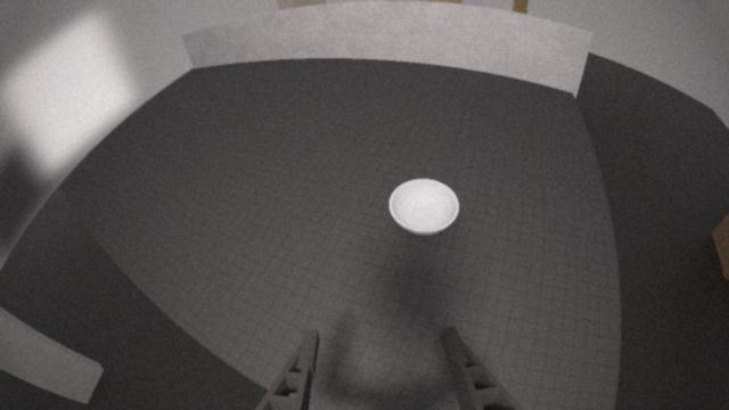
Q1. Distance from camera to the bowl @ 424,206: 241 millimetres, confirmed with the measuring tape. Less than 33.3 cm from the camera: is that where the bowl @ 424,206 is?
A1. Yes.

